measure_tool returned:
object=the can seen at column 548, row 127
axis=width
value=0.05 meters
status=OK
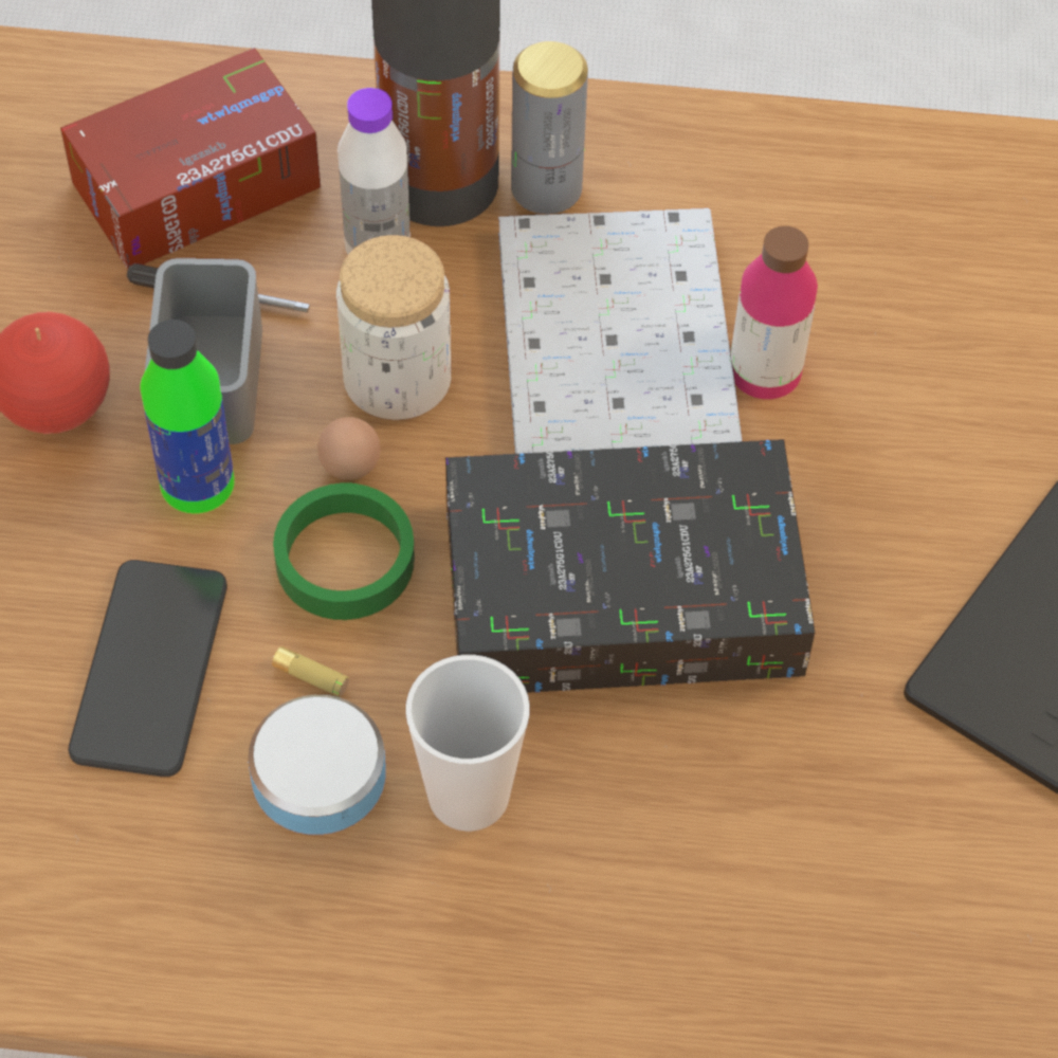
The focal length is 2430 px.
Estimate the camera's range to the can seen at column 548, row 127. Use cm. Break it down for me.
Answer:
True span = 5.0 cm, as given
Edge pixels: (512, 127), (584, 128)
Span in the image = sqrt((584 - 512)**2 + (128 - 127)**2) = 72 px
Distance from the camera = focal length * true span / span in the image = 2430 * 5.0 / 72 = 168.8 cm
